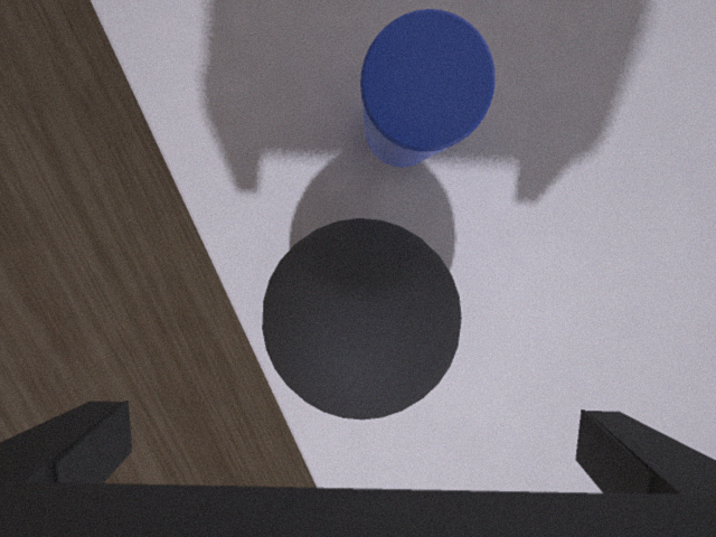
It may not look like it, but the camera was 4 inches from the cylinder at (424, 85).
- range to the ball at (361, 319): 4.9 inches
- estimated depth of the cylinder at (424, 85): 4 inches
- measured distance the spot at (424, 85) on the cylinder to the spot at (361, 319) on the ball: 2.5 inches
